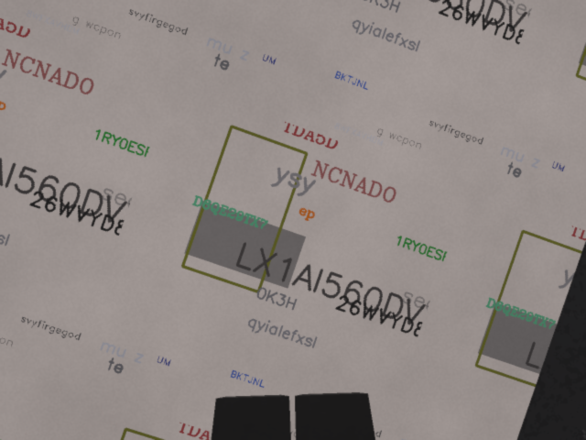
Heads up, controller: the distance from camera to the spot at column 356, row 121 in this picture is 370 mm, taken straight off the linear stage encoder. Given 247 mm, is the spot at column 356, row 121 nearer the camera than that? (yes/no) No
